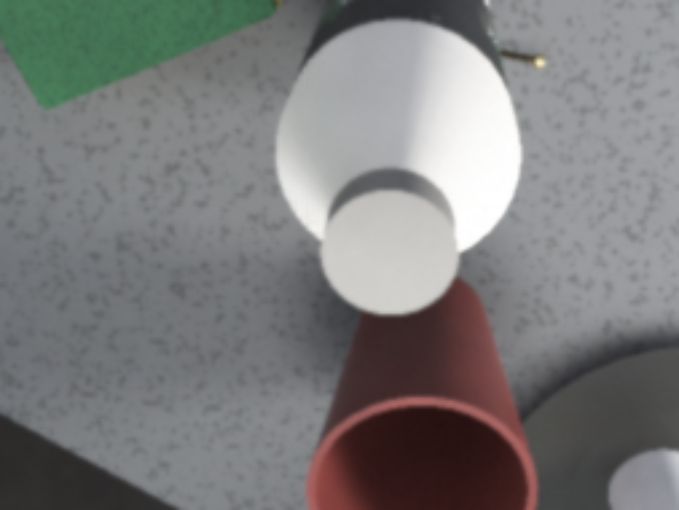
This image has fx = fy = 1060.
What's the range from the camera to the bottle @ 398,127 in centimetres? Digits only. 24.9
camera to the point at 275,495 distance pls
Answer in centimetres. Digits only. 50.4
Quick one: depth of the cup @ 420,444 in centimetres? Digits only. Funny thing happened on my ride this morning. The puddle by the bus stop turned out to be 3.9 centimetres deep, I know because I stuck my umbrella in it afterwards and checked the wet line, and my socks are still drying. 42.7
